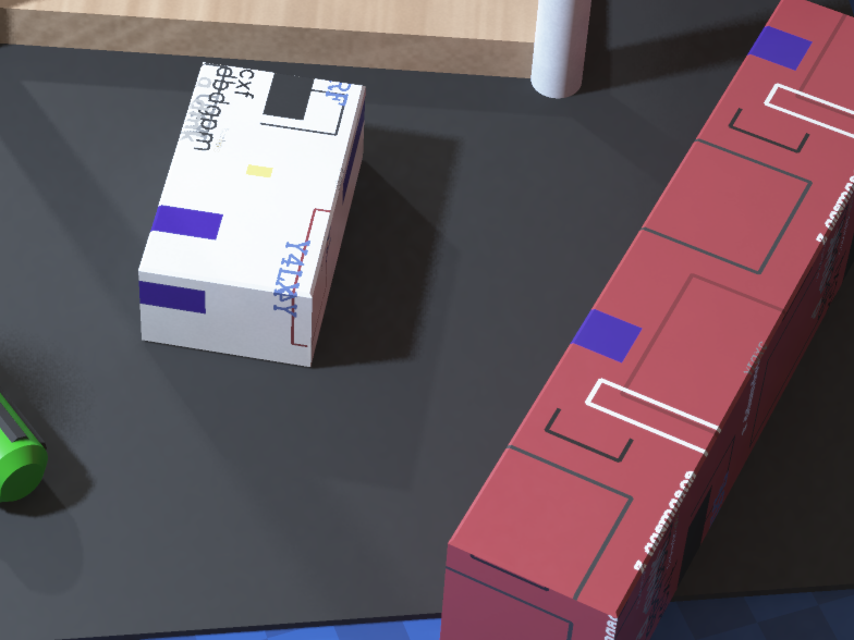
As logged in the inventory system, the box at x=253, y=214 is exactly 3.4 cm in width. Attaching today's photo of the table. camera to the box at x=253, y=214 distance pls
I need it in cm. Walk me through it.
Actual size = 3.4 cm (as stated)
Edges: (163, 190), (342, 234)
Apparent size = √((342 - 163)² + (234 - 190)²) = 184 px
Focal length ≈ 2850 px
Depth = focal length · actual size / apparent size = 2850 · 3.4 / 184 = 52.7 cm
